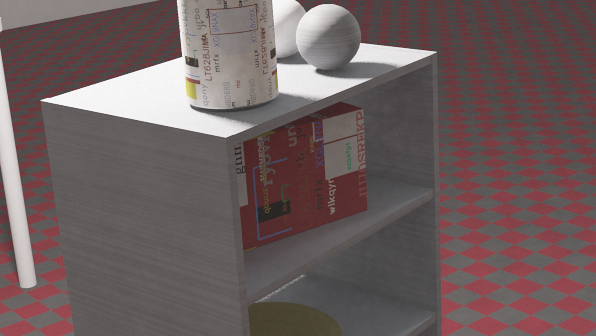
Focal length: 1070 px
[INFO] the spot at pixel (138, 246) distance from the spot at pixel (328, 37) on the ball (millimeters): 236
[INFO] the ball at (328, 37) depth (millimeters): 900
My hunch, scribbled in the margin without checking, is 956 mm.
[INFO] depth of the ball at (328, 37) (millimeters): 900
